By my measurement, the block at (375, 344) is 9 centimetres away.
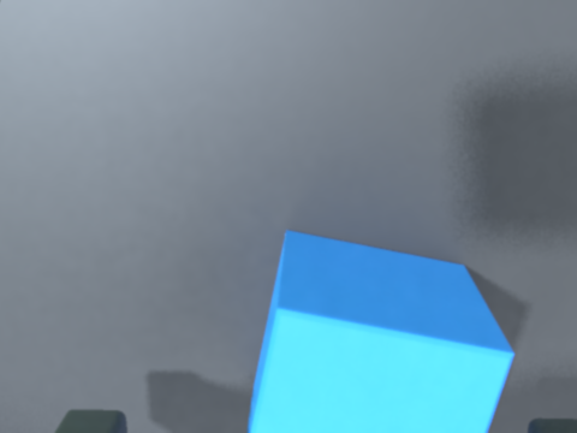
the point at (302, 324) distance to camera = 9 centimetres
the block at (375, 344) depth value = 9 centimetres
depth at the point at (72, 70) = 11 centimetres
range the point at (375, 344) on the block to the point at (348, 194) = 4 centimetres
